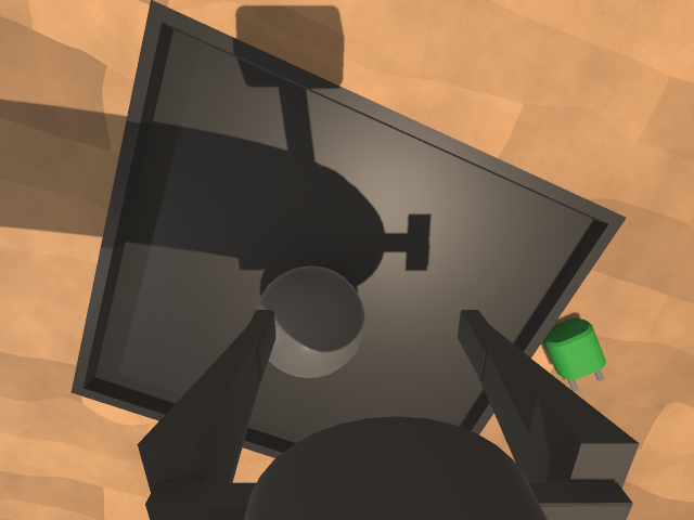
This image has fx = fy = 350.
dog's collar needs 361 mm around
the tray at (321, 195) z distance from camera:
222 mm.
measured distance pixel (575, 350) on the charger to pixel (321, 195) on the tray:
199 mm.
